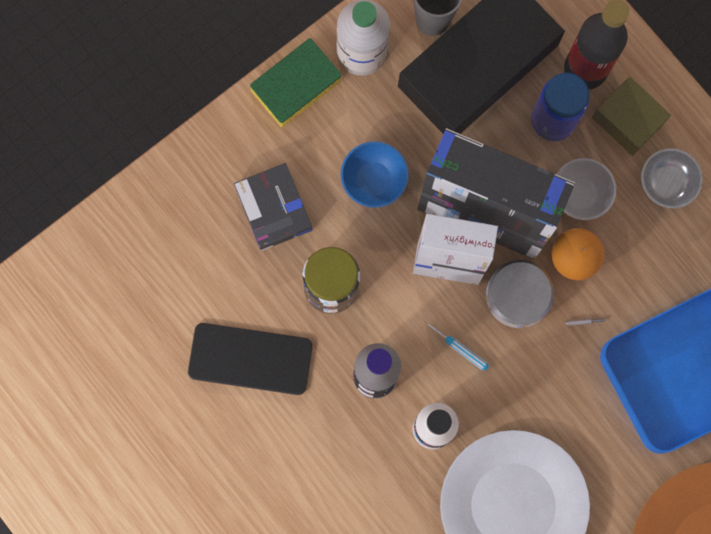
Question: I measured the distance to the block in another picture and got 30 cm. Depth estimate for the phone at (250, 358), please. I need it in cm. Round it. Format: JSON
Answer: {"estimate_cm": 208}

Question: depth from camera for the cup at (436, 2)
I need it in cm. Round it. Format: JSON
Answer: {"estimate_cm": 216}

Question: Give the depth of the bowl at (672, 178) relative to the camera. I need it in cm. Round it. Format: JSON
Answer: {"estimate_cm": 213}

